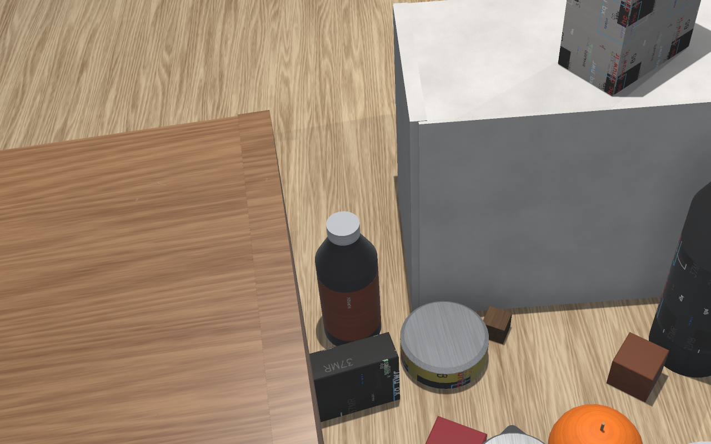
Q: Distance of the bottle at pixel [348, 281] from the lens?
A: 0.807 meters
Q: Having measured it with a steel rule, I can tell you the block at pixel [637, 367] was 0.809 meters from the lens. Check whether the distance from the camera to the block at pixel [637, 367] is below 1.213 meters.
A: Yes
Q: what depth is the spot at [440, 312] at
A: 0.868 meters
